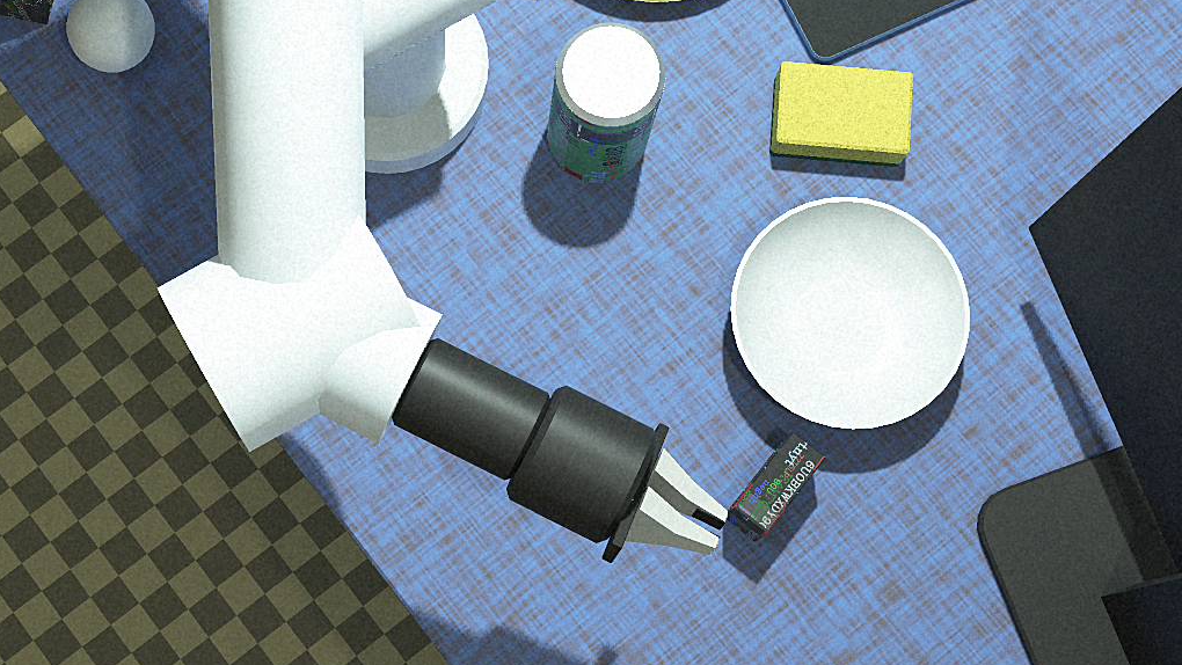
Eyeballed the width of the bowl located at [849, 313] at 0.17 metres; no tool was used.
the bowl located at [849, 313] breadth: 0.15 metres.
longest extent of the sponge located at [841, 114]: 0.09 metres.
